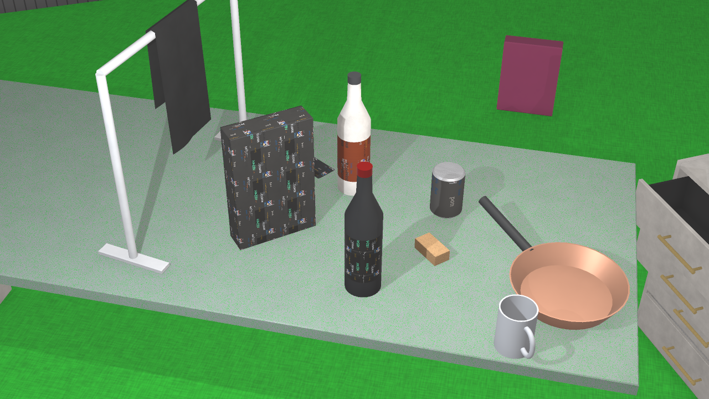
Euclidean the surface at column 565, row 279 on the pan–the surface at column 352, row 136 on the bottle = 56 centimeters
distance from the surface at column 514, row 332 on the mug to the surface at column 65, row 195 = 110 centimeters
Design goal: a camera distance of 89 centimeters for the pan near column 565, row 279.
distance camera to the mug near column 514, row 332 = 171 centimeters
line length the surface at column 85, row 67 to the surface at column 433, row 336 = 307 centimeters
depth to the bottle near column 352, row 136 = 206 centimeters
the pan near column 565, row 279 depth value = 193 centimeters
